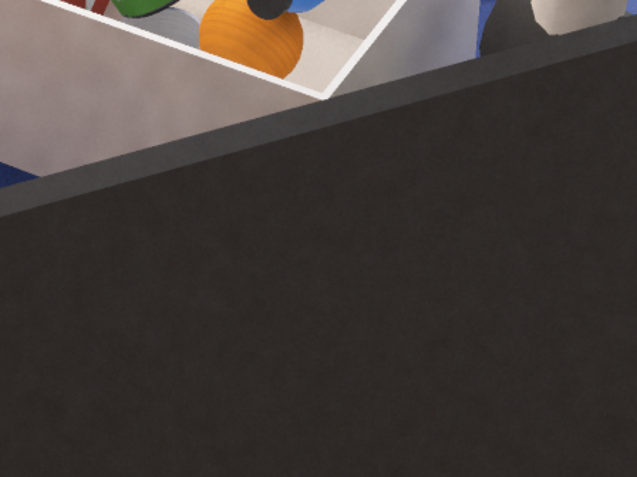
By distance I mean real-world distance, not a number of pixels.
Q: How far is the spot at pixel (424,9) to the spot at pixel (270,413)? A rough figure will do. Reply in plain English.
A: 0.5 m
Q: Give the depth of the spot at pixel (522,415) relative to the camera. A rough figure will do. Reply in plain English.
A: The camera is 1.8 m from the spot at pixel (522,415).
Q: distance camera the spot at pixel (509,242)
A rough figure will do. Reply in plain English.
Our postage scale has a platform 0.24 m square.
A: I'd estimate 1.7 m.
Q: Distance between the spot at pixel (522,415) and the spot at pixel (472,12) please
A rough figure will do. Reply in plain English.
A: Looks like 0.5 m.
